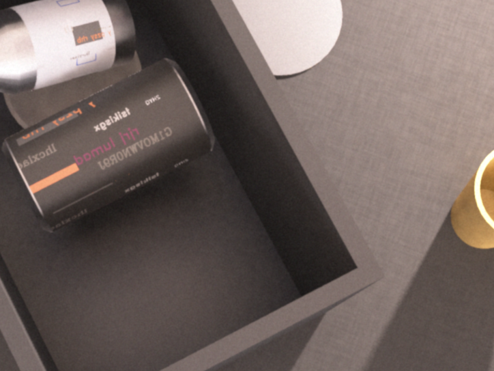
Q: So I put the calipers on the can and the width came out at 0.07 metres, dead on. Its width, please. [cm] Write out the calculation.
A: True size ≈ 7.0 cm (from the question)
Answer: 7.0 cm
